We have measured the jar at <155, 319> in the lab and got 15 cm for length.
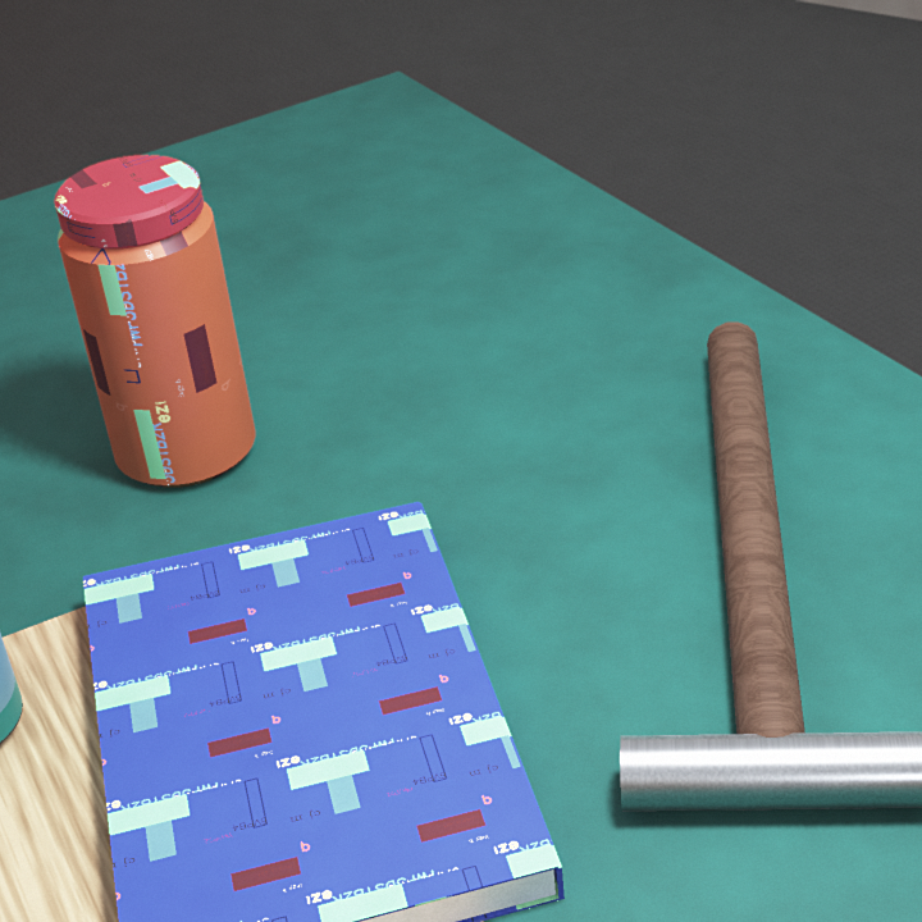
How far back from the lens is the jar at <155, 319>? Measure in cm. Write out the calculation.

True size ~ 15.0 cm (given)
Endpoints: (118, 159), (199, 483)
Apparent size = sqrt((199 - 118)**2 + (483 - 159)**2) = 334 px
Focal length ~ 1670 px
Distance = focal length * true size / apparent size = 1670 * 15.0 / 334 = 75.0 cm
